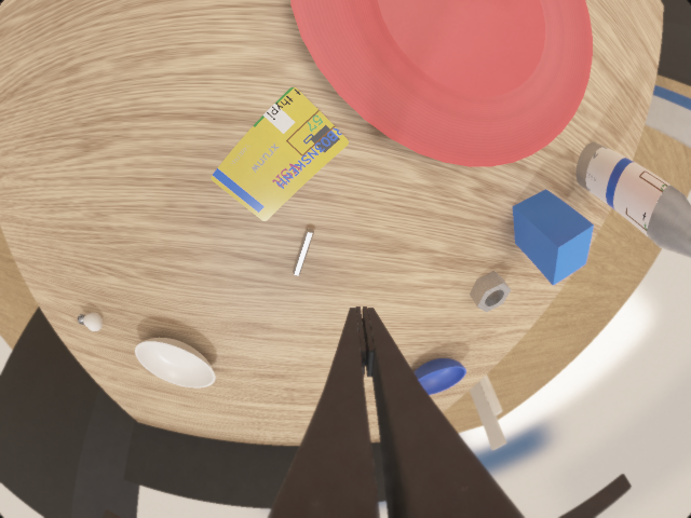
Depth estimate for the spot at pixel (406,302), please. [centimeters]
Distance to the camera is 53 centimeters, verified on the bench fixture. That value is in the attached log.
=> 53
